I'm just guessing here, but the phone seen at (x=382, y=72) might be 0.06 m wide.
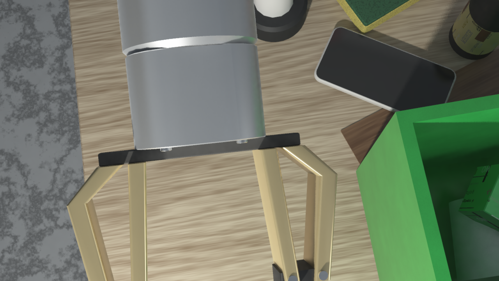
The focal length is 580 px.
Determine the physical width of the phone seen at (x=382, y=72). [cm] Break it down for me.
Depth ≈ 65.1 cm
Opposite edges: (373, 104), (395, 47)
Size in pixels = √((395 - 373)² + (104 - 47)²) = 61 px
Actual size = depth · size in pixels / focal length = 65.1 · 61 / 580 = 6.8 cm
